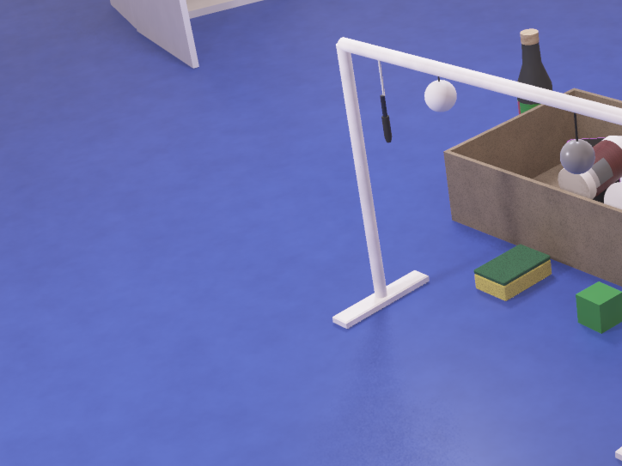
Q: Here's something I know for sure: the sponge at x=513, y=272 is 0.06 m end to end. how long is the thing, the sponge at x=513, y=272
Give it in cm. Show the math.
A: Real size ≈ 6.0 cm, as given
Answer: 6.0 cm
